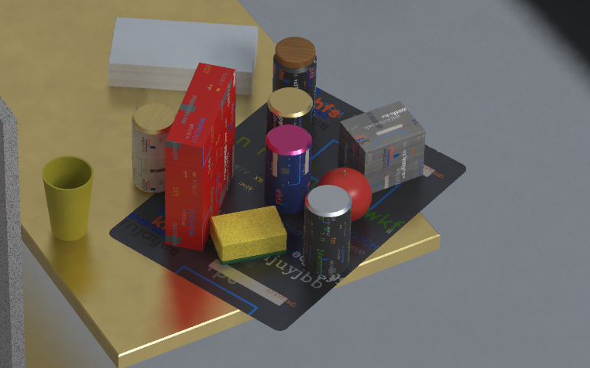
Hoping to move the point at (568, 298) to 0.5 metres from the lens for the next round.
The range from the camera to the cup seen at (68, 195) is 5.41 metres.
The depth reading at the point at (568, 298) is 6.35 metres.
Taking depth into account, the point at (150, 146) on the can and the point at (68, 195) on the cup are 0.16 metres apart.
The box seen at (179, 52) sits 5.72 metres from the camera.
